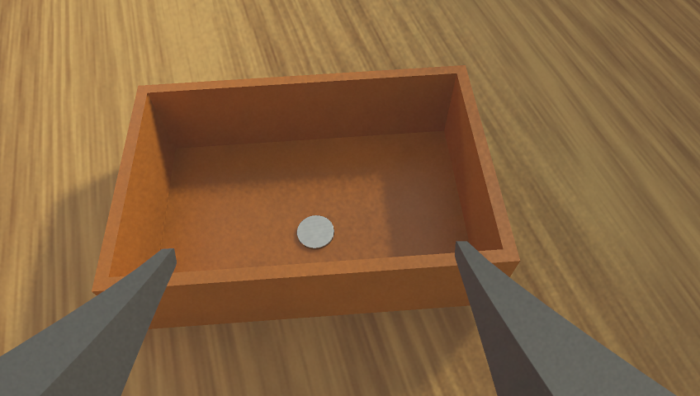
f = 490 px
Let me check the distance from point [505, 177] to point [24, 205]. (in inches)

The distance is about 10.9in.

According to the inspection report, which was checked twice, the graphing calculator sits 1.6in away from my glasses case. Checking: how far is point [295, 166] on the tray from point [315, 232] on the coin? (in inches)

Close to 1.9in.

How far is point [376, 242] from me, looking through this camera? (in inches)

Its depth is about 10.3in.

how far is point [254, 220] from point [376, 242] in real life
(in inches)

Just about 2.7in.

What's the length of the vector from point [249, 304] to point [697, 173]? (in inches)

Close to 10.3in.

